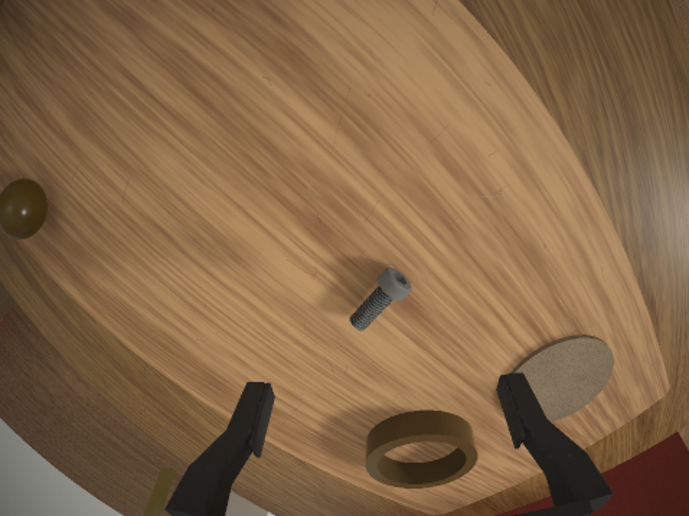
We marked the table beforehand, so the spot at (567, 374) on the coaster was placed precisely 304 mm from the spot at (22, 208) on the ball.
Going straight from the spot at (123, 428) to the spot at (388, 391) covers 1617 mm.
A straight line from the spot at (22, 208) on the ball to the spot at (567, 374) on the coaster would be 304 mm long.
